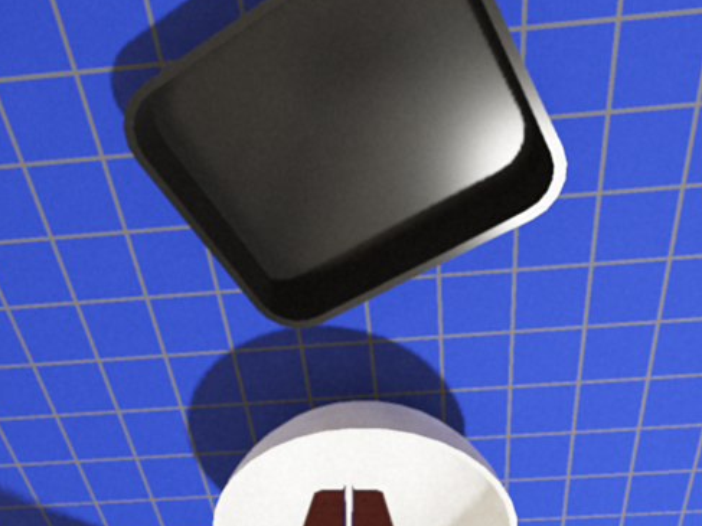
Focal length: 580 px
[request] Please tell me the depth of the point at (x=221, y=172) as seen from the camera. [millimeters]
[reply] Around 286 mm
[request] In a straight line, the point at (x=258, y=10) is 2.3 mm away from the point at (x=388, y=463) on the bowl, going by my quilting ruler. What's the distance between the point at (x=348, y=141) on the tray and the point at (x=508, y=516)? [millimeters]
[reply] Around 221 mm
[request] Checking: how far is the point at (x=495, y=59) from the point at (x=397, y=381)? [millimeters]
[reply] Around 191 mm
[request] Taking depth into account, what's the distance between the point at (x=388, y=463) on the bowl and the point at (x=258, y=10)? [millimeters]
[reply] 2.3 mm can't be right. It looks like about 282 mm.
